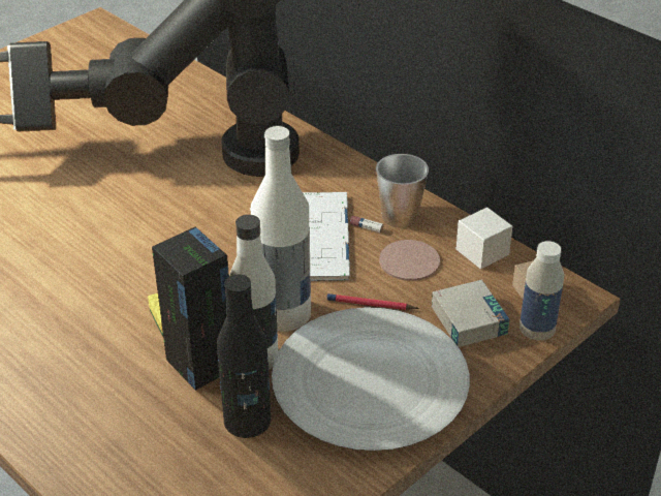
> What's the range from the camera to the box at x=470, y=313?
The box at x=470, y=313 sits about 1.59 m away.
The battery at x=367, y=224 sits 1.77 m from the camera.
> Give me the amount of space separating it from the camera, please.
1.77 m from the camera.
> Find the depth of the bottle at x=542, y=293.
1.54 m from the camera.
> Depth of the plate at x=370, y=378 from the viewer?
1.53 m from the camera.
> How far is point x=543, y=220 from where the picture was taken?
2.05 m.
